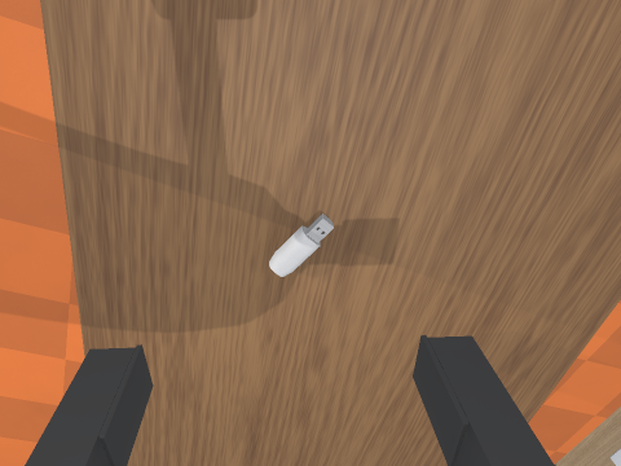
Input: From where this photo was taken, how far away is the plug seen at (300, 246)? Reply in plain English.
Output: I'd estimate 190 mm.
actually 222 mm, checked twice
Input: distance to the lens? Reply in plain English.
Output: I'll go with the given 222 mm.
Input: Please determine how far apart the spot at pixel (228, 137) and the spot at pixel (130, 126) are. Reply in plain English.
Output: Straight line: 51 mm.
